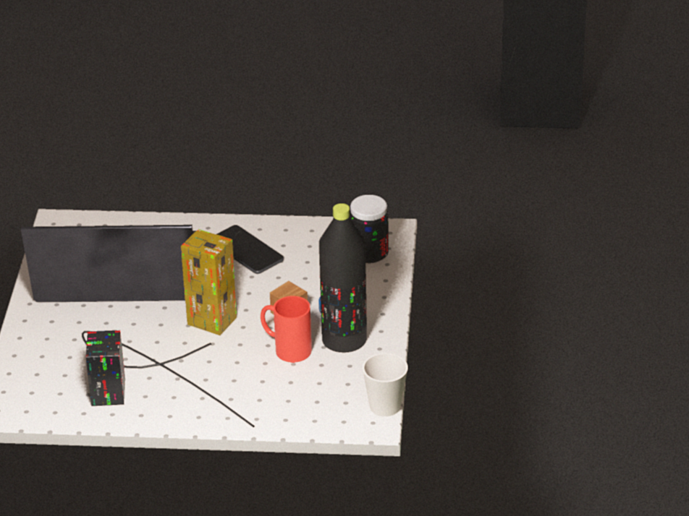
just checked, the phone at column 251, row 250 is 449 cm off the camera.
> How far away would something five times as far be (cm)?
2245 cm.
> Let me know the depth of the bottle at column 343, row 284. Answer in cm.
413 cm.
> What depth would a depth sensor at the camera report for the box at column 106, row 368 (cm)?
407 cm.
